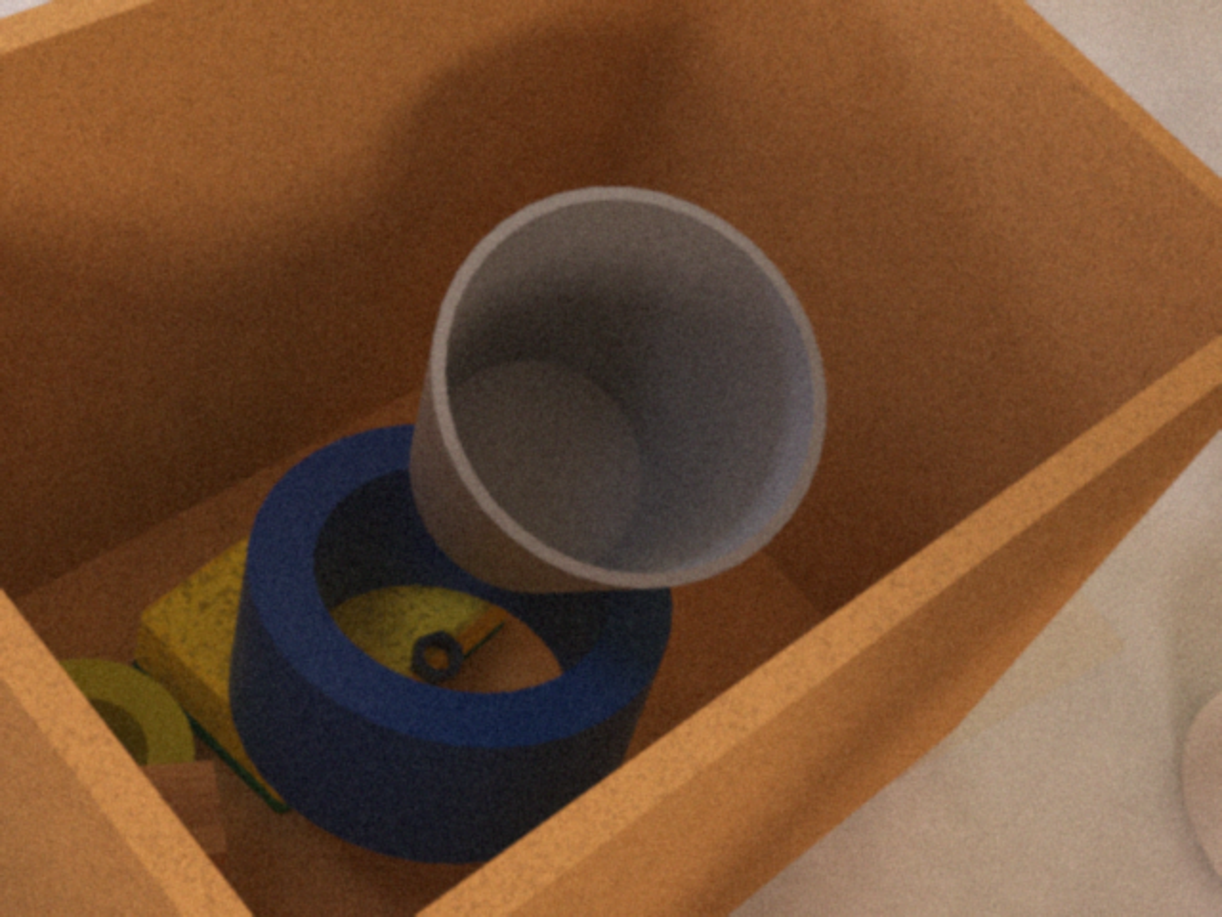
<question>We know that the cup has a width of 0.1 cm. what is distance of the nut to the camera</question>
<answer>54.4 cm</answer>
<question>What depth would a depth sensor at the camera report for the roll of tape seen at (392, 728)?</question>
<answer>45.6 cm</answer>
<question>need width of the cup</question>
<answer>It looks closer to 9.1 cm, so I'd double-check that 0.1 cm.</answer>
